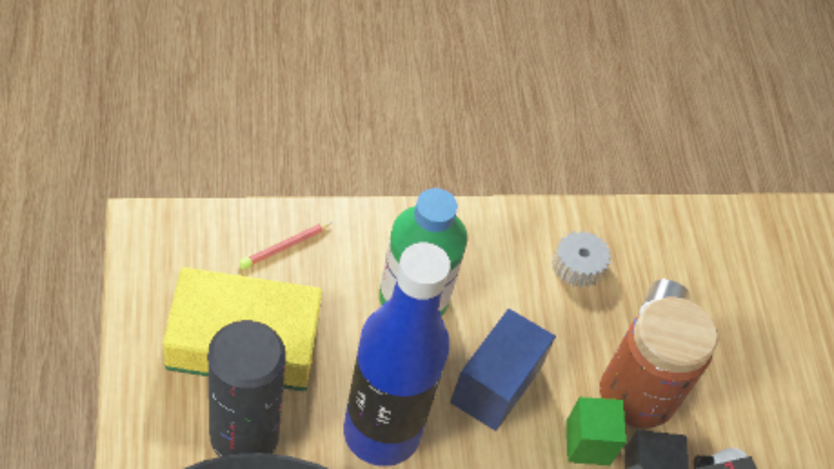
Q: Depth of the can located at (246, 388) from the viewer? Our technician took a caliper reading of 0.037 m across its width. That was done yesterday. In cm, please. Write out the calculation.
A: Real size ≈ 3.7 cm (given)
Edge pixels: (209, 388), (282, 388)
Size in pixels = 282 - 209 = 73 px
Focal length ≈ 1230 px
Depth = focal length × real size / size in pixels = 1230 × 3.7 / 73 = 62.3 cm
